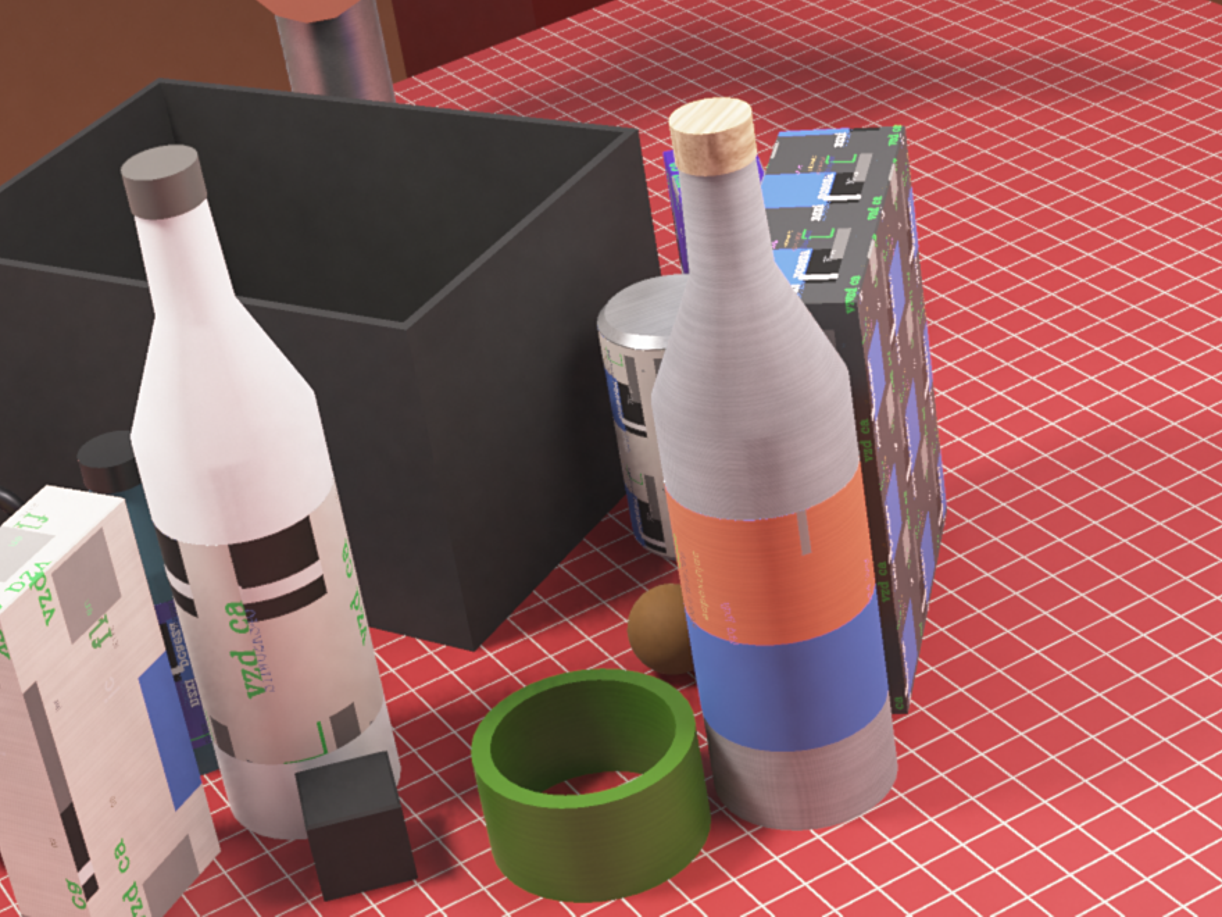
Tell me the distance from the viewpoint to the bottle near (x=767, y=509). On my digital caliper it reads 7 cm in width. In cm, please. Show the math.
Actual size = 7.0 cm, as given
Endpoints: (663, 476), (858, 451)
Size in the image = sqrt((858 - 663)^2 + (476 - 451)^2) = 197 px
Focal length: about 2800 px
Distance = focal length * actual size / size in the image = 2800 * 7.0 / 197 = 99.5 cm
